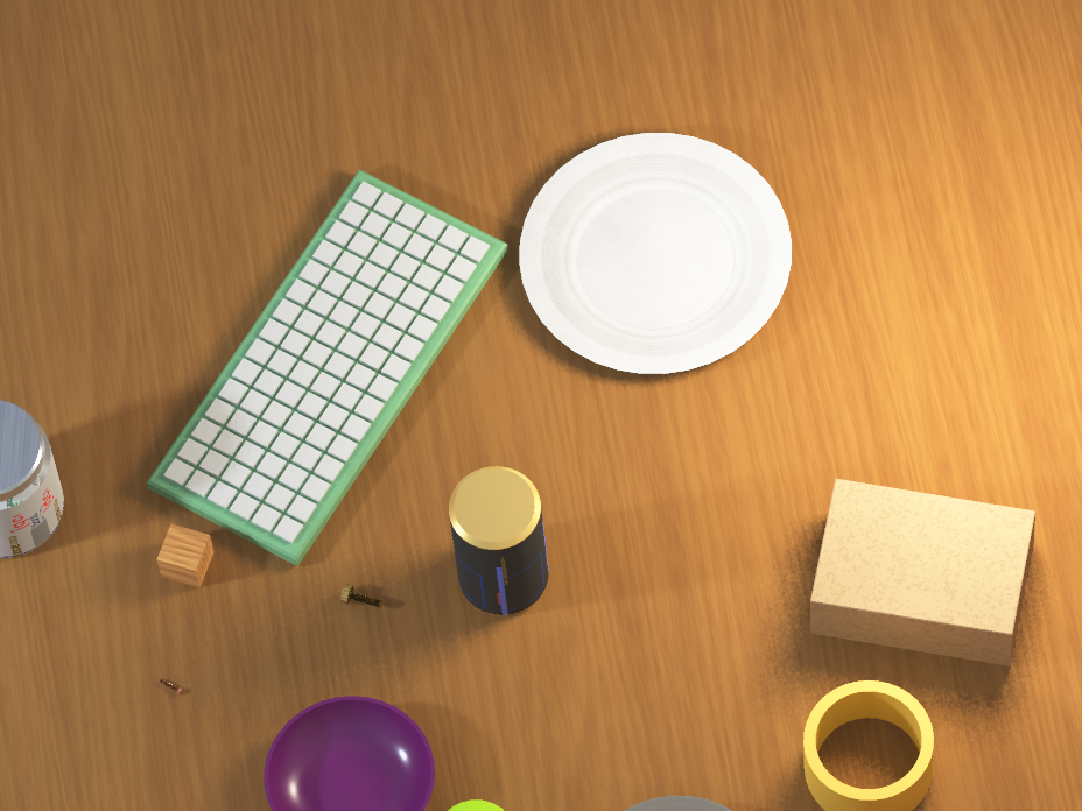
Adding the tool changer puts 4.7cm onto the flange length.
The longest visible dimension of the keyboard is 30cm.
